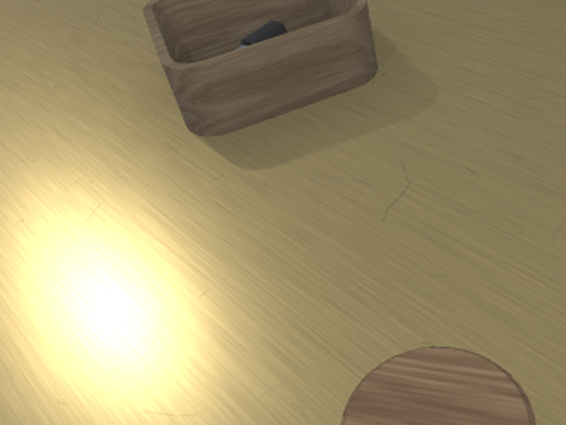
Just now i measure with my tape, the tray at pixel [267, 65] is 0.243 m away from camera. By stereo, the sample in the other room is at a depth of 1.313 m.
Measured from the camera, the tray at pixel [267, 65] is 0.243 m away.
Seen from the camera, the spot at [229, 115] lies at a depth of 0.251 m.
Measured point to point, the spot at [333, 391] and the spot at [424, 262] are 0.046 m apart.
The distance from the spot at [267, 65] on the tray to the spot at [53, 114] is 0.109 m.
